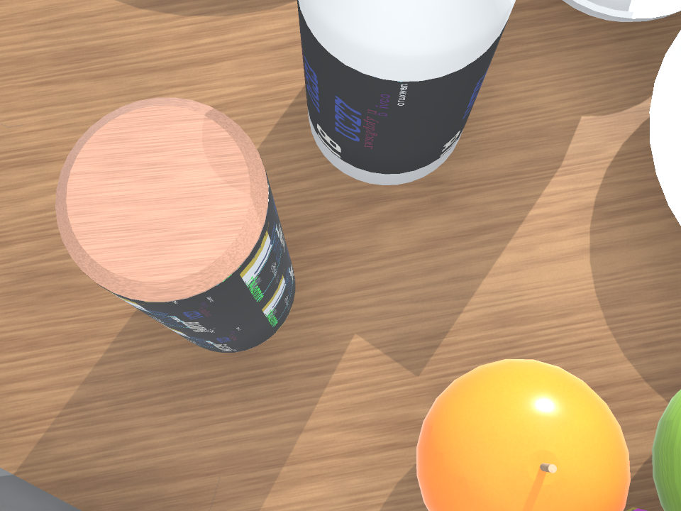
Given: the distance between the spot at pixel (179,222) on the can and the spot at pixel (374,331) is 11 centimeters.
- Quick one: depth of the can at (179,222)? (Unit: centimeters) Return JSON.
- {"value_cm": 15}
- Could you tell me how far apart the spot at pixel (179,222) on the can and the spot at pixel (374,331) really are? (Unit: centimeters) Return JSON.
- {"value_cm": 11}
